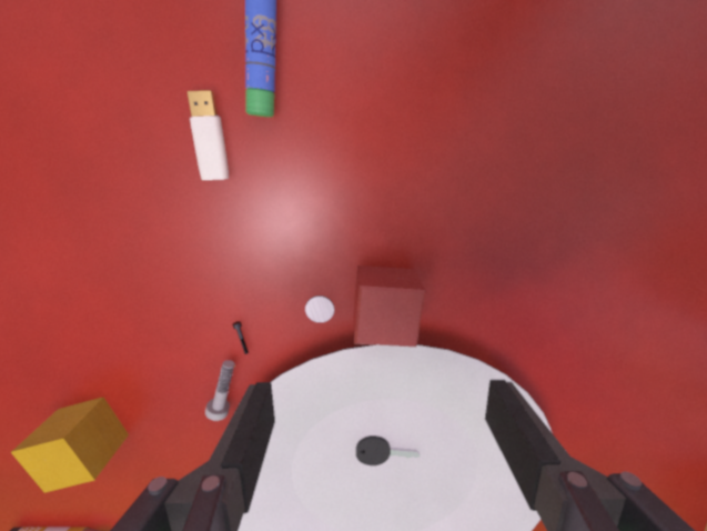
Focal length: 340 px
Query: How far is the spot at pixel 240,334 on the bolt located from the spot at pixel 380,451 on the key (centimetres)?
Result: Roughly 13.5 cm
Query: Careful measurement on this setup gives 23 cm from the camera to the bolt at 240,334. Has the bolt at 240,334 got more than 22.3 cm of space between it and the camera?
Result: Yes
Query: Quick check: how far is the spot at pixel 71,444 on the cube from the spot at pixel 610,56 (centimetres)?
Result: Roughly 39.6 cm
